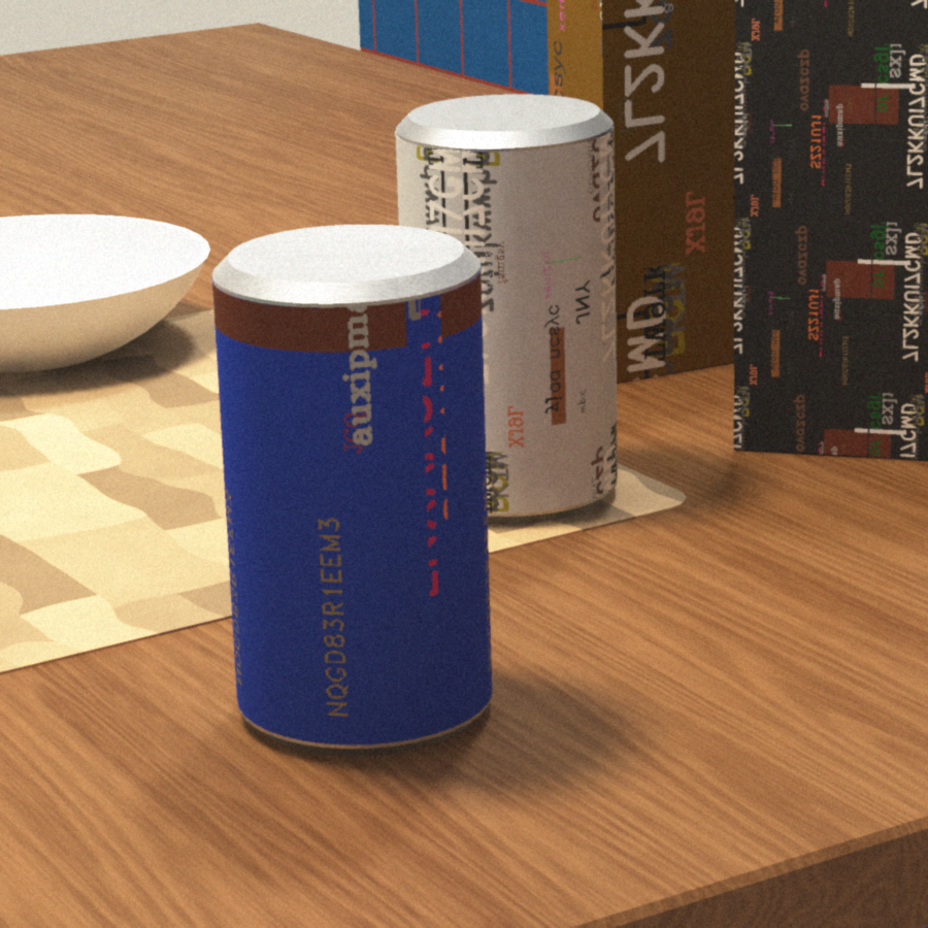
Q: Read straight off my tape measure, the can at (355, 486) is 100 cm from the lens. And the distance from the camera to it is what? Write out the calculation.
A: Depth ≈ 100.0 cm, as given
Answer: 100.0 cm
